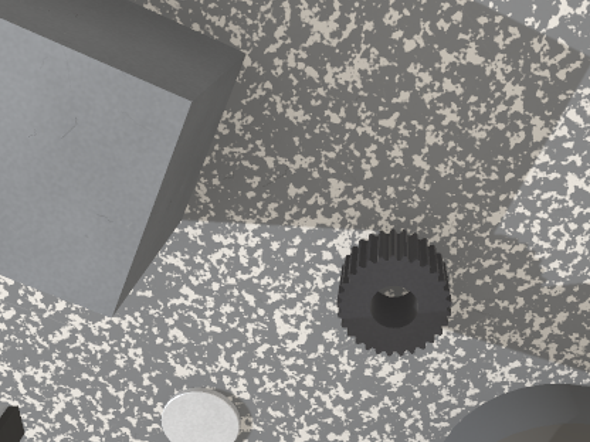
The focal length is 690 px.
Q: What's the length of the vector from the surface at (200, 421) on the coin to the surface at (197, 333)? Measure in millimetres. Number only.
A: 25
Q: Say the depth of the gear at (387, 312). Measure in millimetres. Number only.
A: 159
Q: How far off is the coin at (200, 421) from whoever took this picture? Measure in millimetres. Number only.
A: 185
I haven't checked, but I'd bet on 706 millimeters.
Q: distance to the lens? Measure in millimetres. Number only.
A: 185
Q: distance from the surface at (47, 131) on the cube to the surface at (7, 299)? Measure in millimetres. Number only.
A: 80
